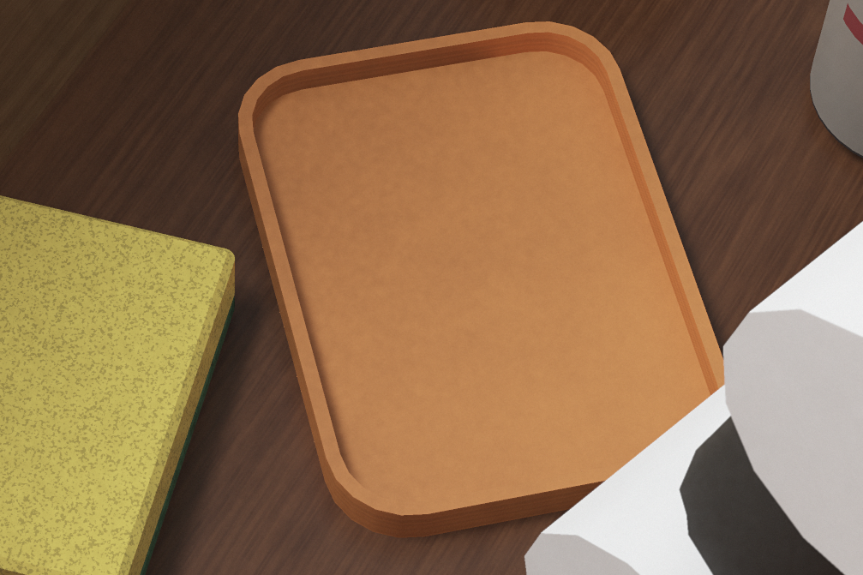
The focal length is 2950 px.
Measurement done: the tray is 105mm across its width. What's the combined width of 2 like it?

Going by the figure you gave, it's 210mm.

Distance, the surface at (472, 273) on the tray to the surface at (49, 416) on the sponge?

I get 121mm.

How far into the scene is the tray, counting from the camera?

The depth is 757mm.

